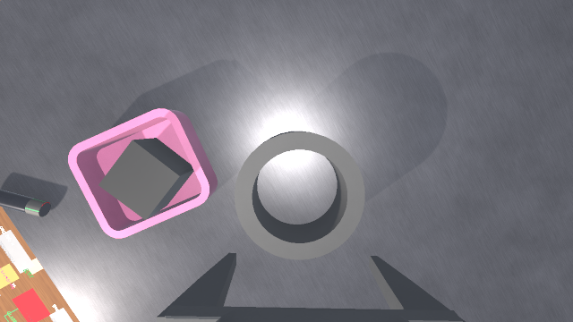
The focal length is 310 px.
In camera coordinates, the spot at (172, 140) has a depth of 11 in.
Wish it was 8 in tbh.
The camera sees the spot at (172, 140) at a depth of 11 in.
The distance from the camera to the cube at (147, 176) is 9 in.
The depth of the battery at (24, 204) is 11 in.
